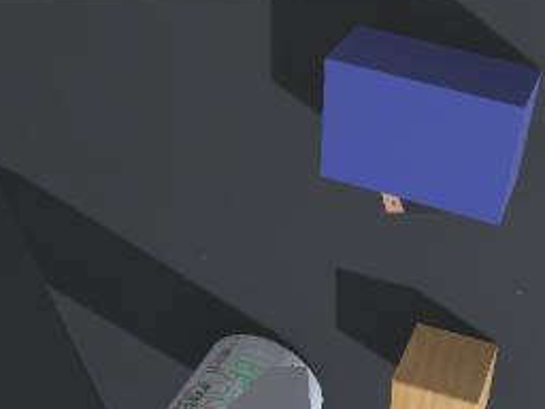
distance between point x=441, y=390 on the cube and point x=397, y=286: 52 mm.
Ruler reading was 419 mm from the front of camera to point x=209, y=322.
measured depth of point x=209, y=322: 419 mm.
